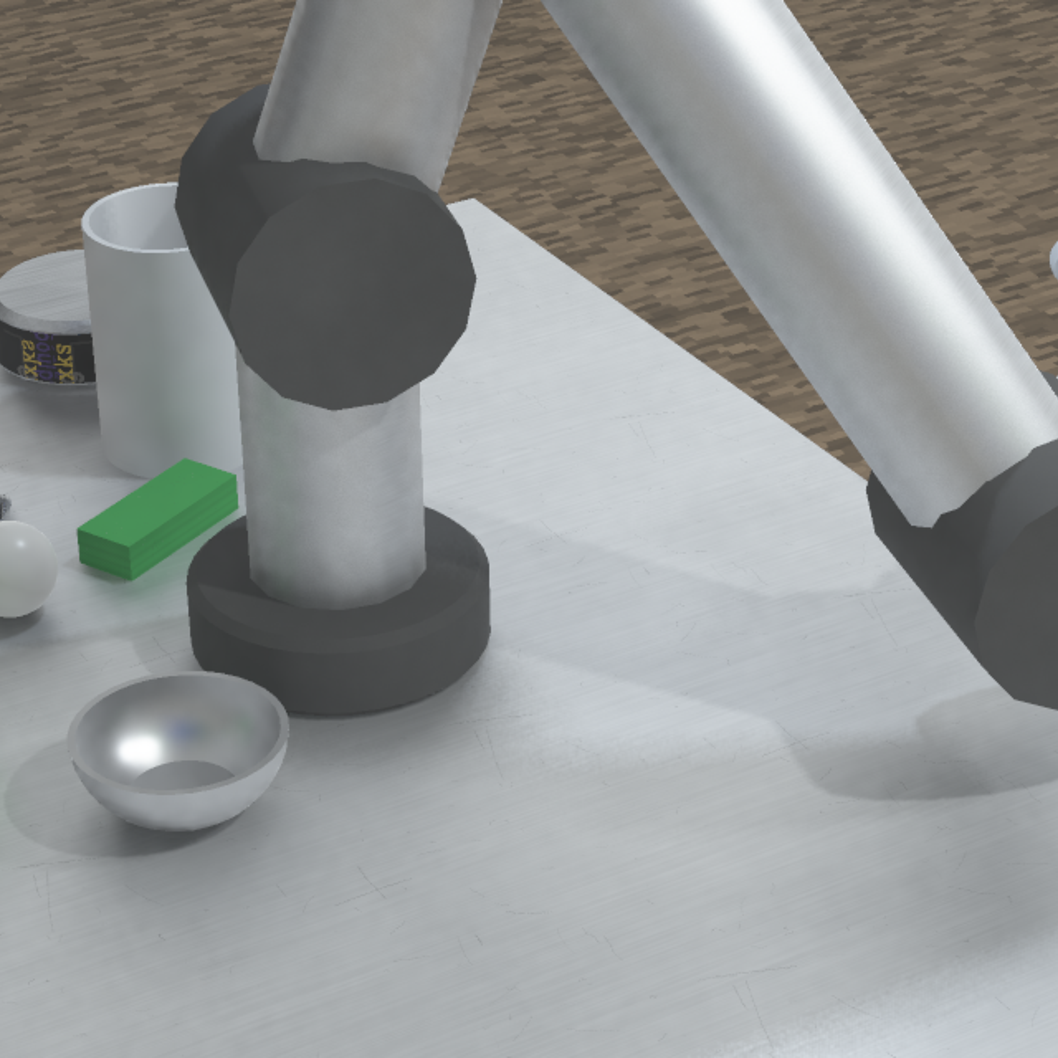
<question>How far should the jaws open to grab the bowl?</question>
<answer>About 8.1 centimetres.</answer>
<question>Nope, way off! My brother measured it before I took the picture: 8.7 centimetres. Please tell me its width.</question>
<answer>8.7 centimetres.</answer>
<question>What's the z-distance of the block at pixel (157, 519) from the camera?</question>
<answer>About 138.6 centimetres.</answer>
